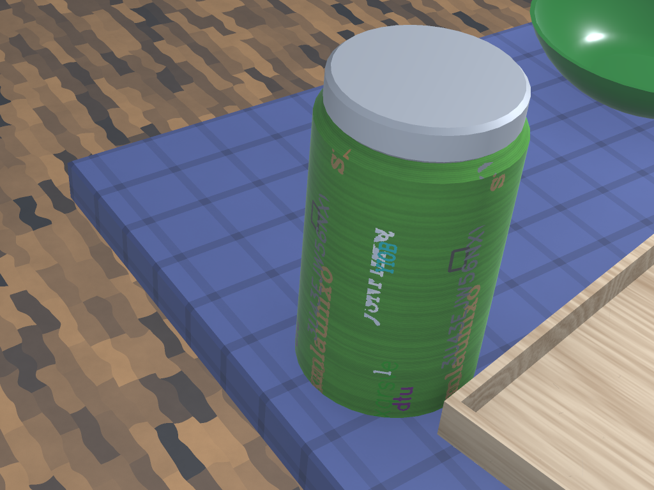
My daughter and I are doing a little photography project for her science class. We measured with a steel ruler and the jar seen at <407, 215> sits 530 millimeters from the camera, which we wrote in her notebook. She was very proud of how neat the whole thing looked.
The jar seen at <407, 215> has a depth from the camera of 530 millimeters.
